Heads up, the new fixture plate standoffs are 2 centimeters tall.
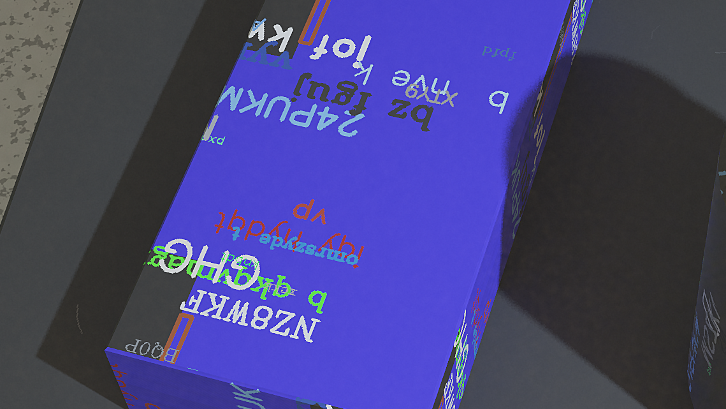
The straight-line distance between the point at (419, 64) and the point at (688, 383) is 12 centimeters.
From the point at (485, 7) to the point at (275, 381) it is 13 centimeters.
